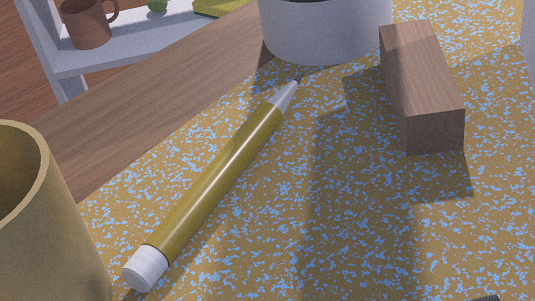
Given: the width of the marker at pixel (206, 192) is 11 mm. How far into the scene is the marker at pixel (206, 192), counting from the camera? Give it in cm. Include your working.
Actual size = 1.1 cm (your figure)
Edge pixels: (204, 169), (228, 189)
Apparent size = √((228 − 204)² + (189 − 169)²) = 31 px
Focal length ≈ 700 px
Depth = focal length × actual size / apparent size = 700 × 1.1 / 31 = 24.8 cm
